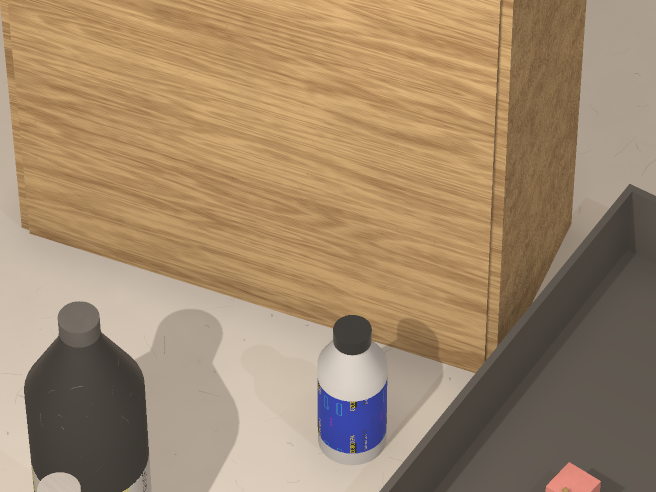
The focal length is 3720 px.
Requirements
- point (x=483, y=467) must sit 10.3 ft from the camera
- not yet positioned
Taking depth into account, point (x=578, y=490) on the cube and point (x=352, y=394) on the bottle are 0.6 ft apart.
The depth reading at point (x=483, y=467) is 9.7 ft.
